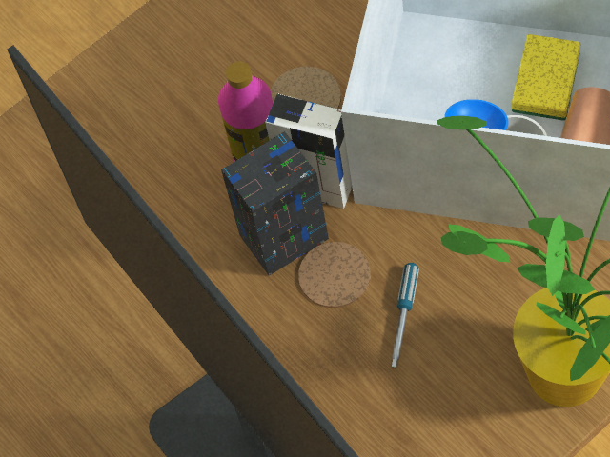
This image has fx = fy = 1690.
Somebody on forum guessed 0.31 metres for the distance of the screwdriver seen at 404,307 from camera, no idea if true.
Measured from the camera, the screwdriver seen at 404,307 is 2.04 metres away.
